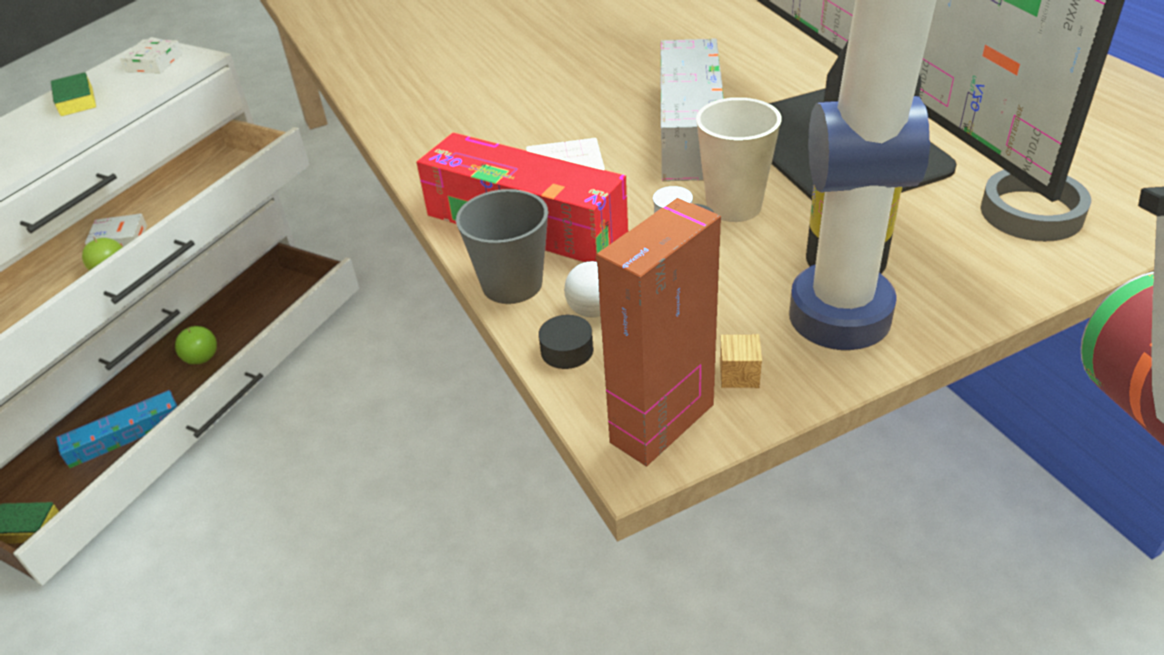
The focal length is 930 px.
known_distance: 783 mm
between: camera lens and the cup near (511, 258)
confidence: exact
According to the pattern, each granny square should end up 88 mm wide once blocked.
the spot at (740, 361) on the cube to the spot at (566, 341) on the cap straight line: 142 mm
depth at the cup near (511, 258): 783 mm
